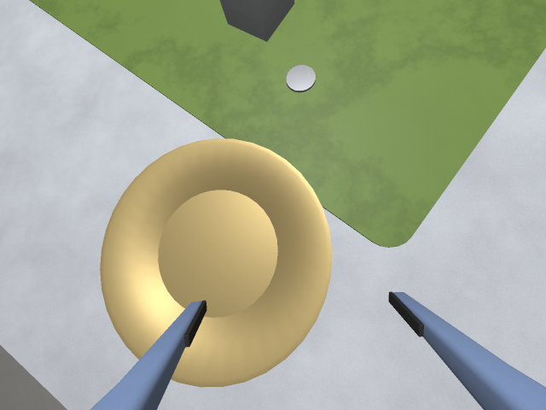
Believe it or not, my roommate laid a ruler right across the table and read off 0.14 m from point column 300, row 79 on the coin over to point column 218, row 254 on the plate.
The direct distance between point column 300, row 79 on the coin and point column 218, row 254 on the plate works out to 0.14 m.
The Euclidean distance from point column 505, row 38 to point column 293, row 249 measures 0.21 m.
